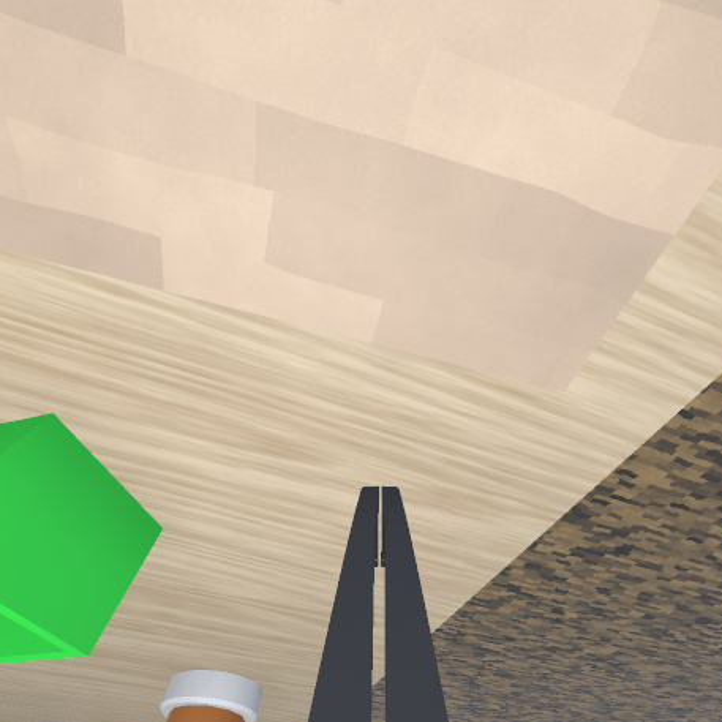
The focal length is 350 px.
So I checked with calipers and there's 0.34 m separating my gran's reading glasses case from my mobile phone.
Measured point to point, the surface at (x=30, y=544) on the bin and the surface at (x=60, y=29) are 0.18 m apart.
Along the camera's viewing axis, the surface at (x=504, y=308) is 0.12 m out.
